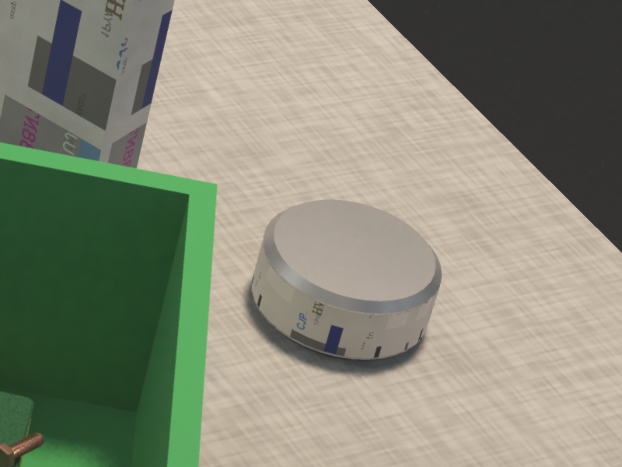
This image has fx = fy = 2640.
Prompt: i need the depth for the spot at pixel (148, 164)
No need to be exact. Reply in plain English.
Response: That's 130 cm.

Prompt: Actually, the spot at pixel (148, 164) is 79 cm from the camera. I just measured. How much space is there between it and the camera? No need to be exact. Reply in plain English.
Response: From what you told me, 79 cm.

